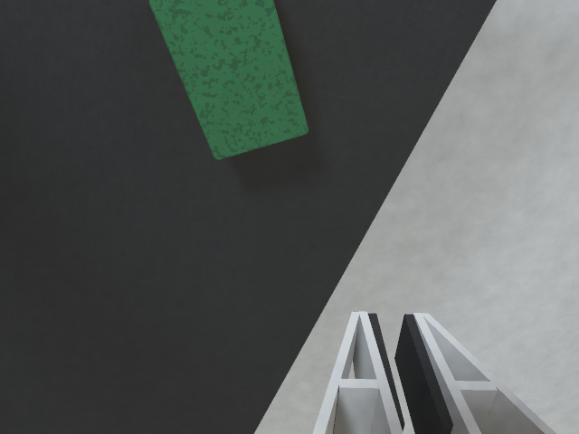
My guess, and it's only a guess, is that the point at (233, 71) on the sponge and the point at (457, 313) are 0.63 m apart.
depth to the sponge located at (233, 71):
0.27 m.
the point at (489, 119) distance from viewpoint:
1.003 m.
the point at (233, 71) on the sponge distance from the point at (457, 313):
1.3 m.
